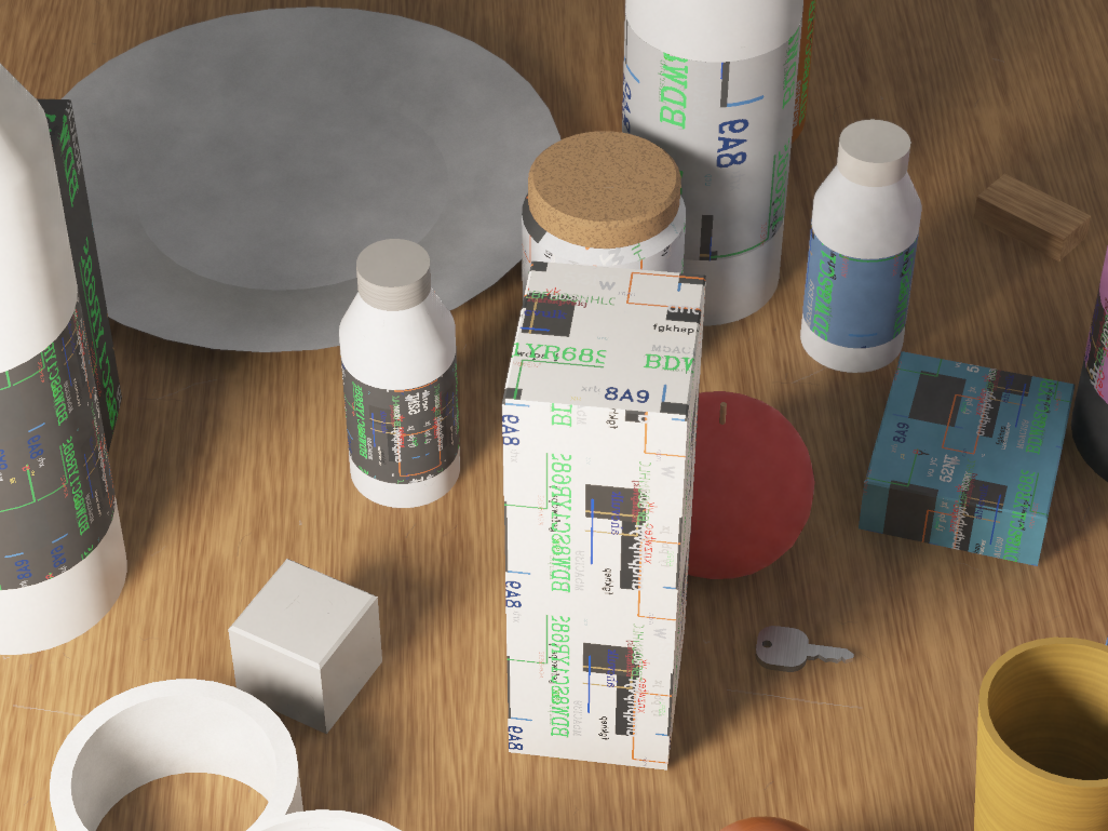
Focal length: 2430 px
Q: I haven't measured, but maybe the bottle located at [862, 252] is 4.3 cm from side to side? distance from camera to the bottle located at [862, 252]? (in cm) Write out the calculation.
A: True span ≈ 4.5 cm
Edges: (810, 240), (914, 251)
Span in pixels = √((914 - 810)² + (251 - 240)²) = 105 px
Depth = focal length · true span / span in pixels = 2430 · 4.5 / 105 = 104.1 cm
